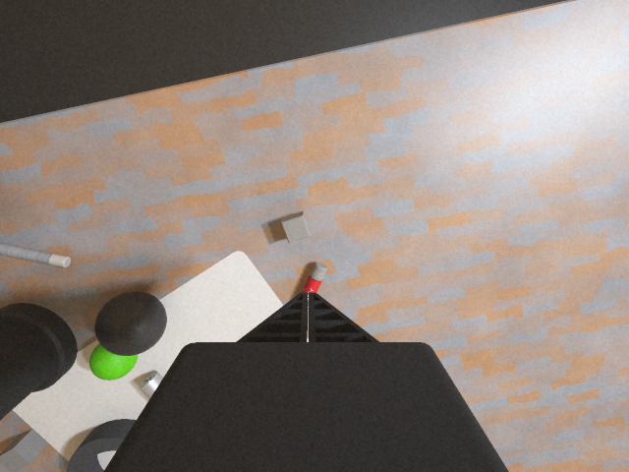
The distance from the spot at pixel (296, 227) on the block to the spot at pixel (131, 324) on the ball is 16 centimetres.
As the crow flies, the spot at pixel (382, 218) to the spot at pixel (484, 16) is 108 centimetres.
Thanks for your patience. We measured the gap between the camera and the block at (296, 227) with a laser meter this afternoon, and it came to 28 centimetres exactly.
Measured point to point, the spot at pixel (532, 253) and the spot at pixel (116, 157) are 40 centimetres apart.
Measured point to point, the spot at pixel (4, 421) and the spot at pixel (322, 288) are 38 centimetres apart.
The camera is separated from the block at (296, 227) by 28 centimetres.
